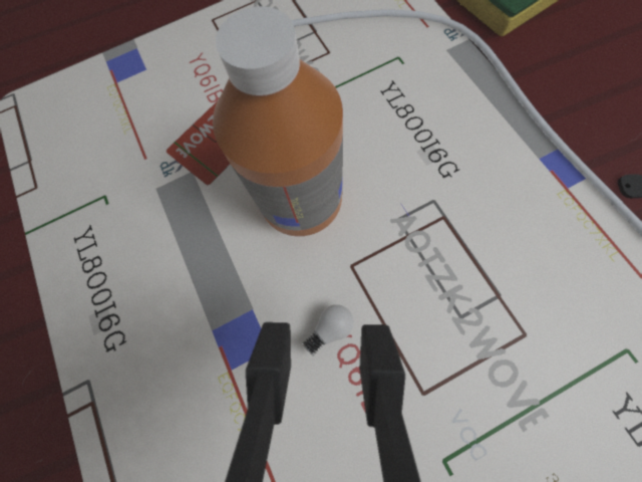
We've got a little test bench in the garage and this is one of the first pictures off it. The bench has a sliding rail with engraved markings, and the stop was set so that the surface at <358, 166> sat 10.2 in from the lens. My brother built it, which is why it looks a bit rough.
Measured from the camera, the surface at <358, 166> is 10.2 in away.
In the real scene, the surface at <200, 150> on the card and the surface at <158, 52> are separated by 4.8 in, point to point.
